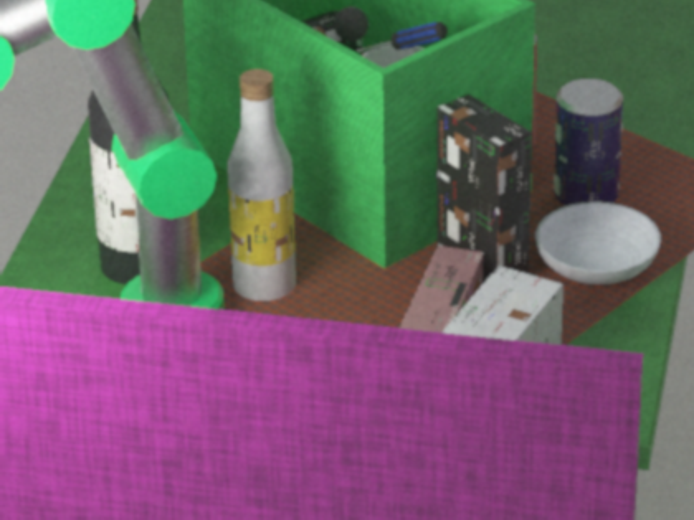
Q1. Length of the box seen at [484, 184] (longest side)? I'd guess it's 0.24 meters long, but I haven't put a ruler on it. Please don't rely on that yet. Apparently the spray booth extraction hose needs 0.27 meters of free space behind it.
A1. 0.18 meters

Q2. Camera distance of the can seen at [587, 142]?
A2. 2.78 meters

